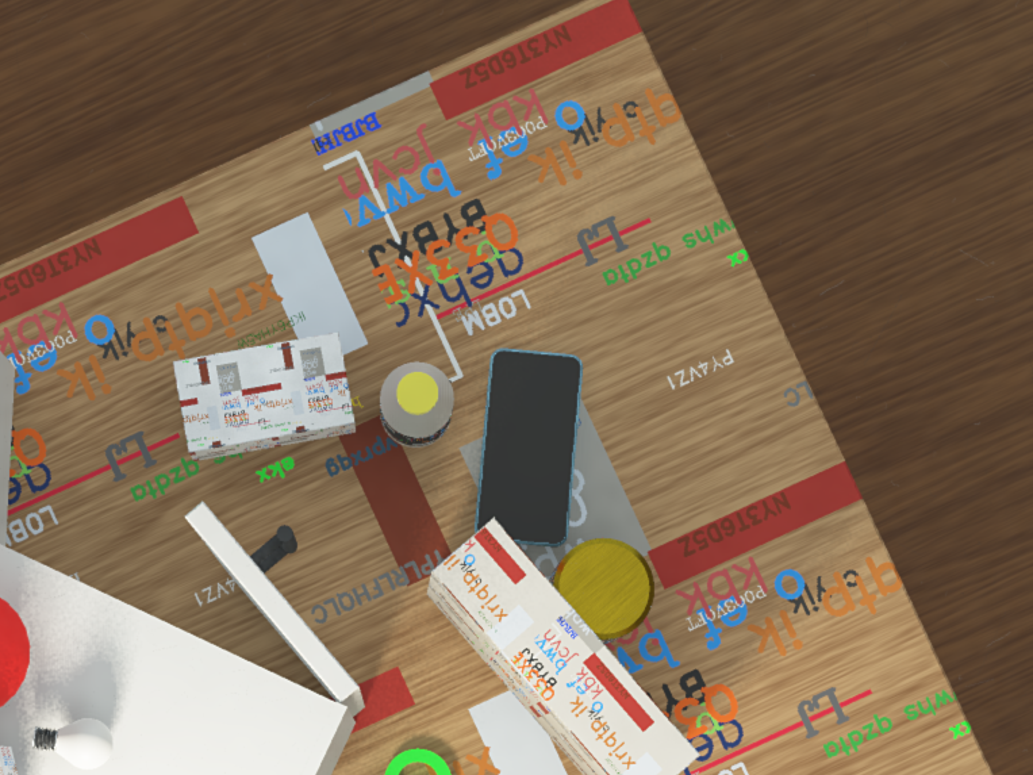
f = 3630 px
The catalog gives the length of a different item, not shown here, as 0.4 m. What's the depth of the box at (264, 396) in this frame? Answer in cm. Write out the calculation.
Actual size ≈ 7.5 cm
Edge pixels: (255, 346), (273, 446)
Size in the image = √((273 − 255)² + (446 − 346)²) = 102 px
Distance from the camera = focal length × actual size ÷ size in the image = 3630 × 7.5 ÷ 102 = 266.9 cm
